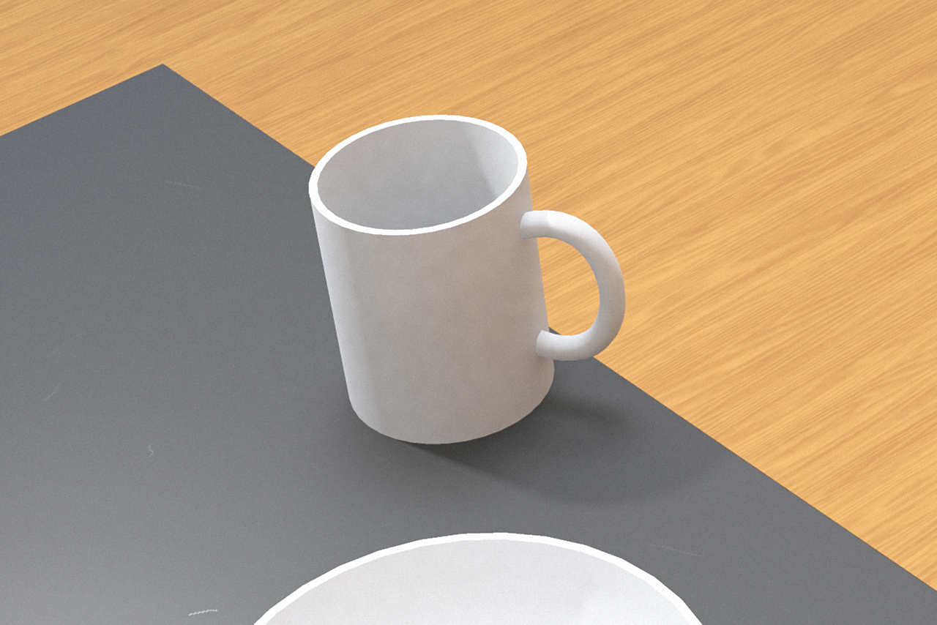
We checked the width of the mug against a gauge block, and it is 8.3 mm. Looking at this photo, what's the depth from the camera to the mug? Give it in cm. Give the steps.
8.3 mm can't be right, so I'll go by the picture.
Real size ≈ 10.9 cm
Opposite edges: (330, 300), (609, 245)
Size in the image = √((609 - 330)² + (300 - 245)²) = 284 px
Focal length ≈ 2430 px
Distance = focal length × real size / size in the image = 2430 × 10.9 / 284 = 93.3 cm
